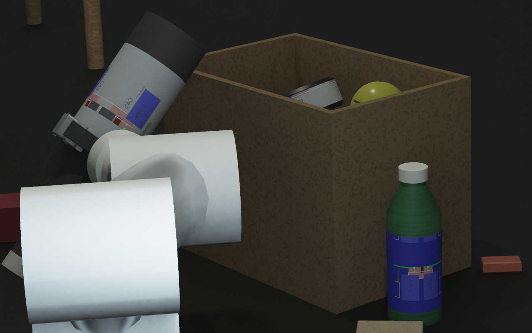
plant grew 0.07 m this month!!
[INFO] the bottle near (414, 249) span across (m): 0.06
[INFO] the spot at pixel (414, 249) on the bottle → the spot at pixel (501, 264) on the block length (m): 0.19
